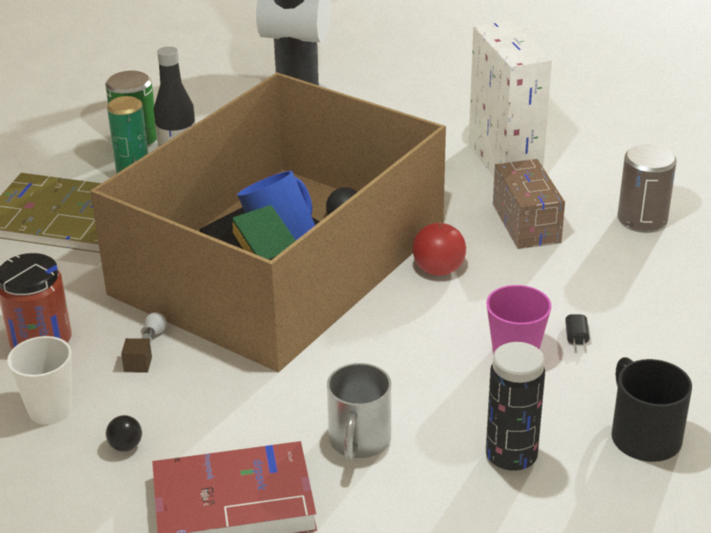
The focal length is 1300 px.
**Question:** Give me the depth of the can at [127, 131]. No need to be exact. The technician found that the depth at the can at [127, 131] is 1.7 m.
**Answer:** 1.7 m

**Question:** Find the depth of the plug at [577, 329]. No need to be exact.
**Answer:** ~1.5 m

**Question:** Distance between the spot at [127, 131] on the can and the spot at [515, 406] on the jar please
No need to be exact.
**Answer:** ~0.7 m

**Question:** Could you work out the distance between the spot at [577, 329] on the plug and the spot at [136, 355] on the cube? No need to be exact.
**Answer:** ~0.5 m

